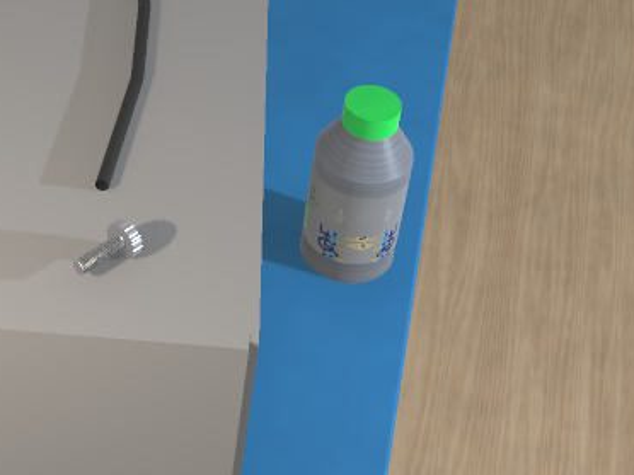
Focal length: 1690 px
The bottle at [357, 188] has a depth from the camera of 89.3 centimetres.
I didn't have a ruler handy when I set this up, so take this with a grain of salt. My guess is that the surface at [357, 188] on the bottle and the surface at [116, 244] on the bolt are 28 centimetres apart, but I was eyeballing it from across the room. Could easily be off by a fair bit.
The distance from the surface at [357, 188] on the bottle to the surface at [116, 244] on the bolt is 30.1 centimetres.
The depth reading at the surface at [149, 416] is 61.6 centimetres.
